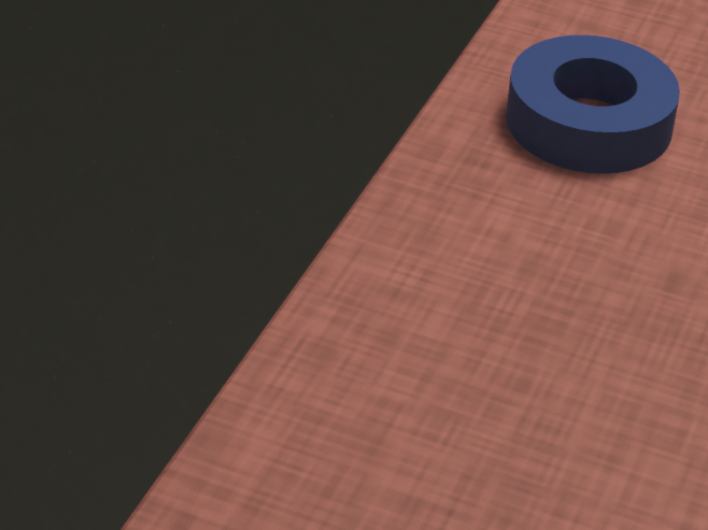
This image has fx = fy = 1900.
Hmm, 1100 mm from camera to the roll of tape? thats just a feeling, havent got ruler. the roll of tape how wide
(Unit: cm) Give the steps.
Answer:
Depth ≈ 70.6 cm
Edges: (509, 90), (675, 118)
Size in the image = √((675 - 509)² + (118 - 90)²) = 168 px
True size = depth × size in the image / focal length = 70.6 × 168 / 1900 = 6.2 cm
